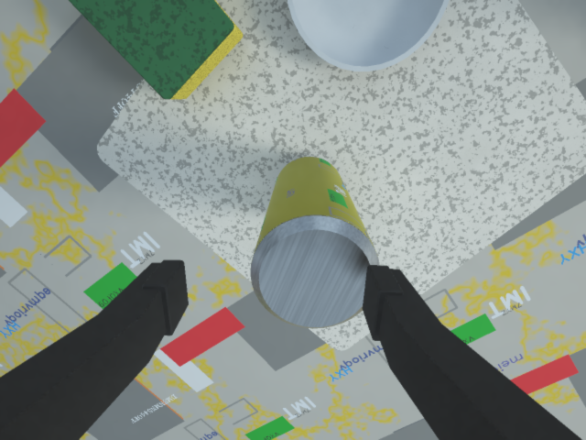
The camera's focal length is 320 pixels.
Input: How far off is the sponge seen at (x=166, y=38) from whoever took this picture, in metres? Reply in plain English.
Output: Looks like 0.183 meters.
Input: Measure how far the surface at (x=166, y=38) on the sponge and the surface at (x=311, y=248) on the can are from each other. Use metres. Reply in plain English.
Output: It's about 0.154 meters.
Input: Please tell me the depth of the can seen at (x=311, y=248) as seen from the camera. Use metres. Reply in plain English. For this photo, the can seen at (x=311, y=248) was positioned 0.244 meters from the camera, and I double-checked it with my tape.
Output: 0.244 meters, as you mentioned.
